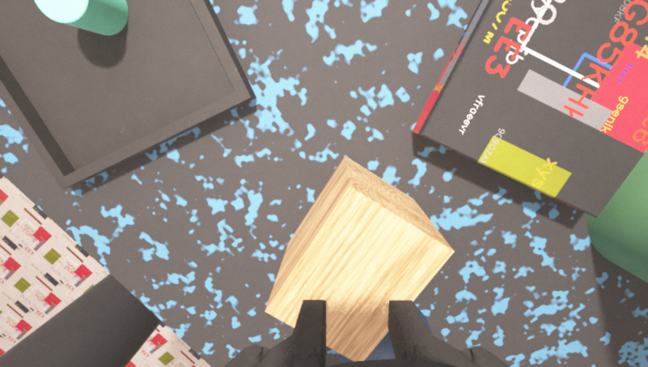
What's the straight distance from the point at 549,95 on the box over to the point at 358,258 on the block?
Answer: 12.5cm.
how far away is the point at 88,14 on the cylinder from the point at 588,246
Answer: 30.7cm.
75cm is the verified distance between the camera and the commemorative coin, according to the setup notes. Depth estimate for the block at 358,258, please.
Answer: 12.7cm.
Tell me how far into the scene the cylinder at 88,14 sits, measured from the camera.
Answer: 14.7cm.
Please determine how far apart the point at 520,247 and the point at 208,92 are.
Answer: 21.4cm.
